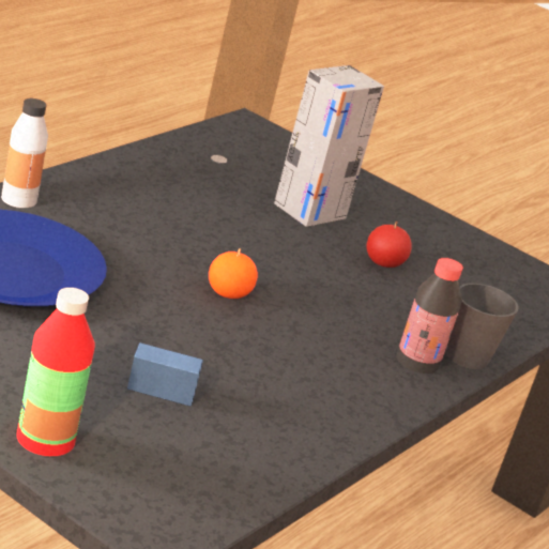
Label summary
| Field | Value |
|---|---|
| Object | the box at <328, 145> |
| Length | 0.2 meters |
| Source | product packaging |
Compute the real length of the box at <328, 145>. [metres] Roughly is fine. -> I'll go with the given 0.2 meters.
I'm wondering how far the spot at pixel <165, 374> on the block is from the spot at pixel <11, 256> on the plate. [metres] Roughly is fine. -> Straight line: 0.3 meters.
